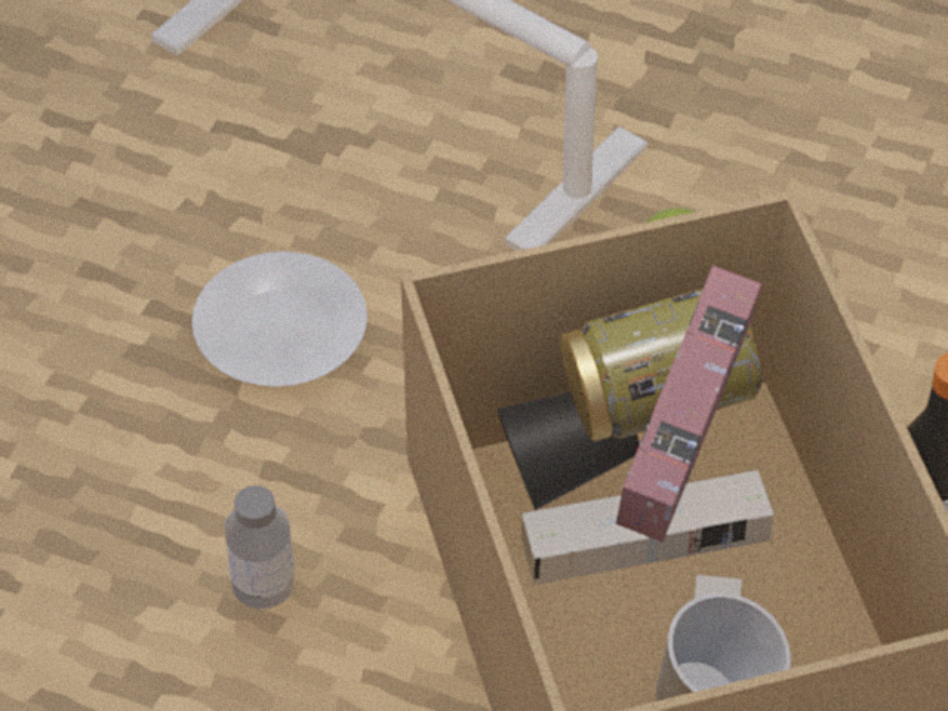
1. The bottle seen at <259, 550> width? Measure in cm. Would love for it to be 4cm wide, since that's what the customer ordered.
around 5cm
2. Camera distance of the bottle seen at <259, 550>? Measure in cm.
around 210cm
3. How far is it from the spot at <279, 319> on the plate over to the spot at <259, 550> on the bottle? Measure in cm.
around 29cm
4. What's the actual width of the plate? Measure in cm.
around 14cm
